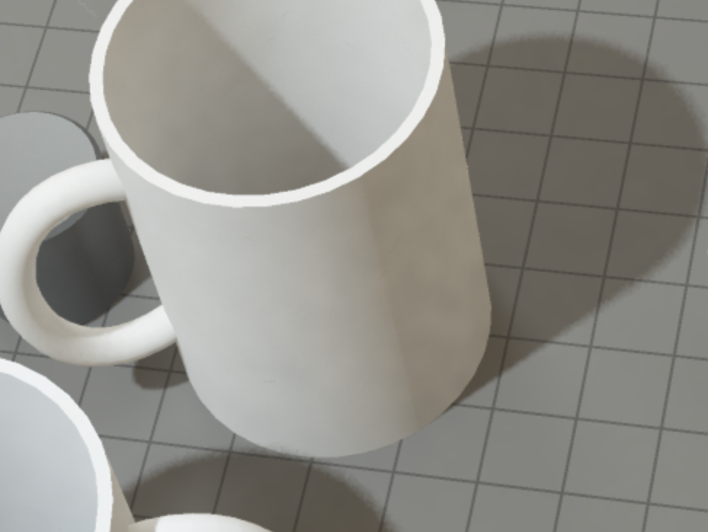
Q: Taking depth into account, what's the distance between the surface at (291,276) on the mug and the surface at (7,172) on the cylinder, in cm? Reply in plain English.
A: About 11 cm, straight-line.
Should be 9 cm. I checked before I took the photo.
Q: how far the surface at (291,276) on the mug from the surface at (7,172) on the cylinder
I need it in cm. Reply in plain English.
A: I get 9 cm.
